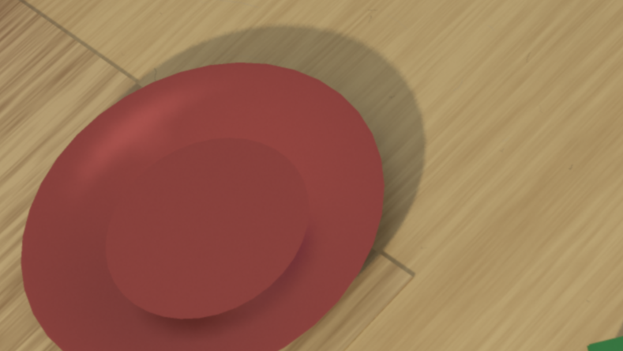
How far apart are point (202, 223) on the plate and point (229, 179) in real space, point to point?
They're about 2.9 cm apart.

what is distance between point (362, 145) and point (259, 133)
It comes to 6.6 cm.

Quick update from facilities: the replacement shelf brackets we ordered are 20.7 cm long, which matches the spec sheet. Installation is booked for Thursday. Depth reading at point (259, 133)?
The depth is 72.6 cm.

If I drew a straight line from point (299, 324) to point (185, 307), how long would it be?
It's about 6.9 cm.

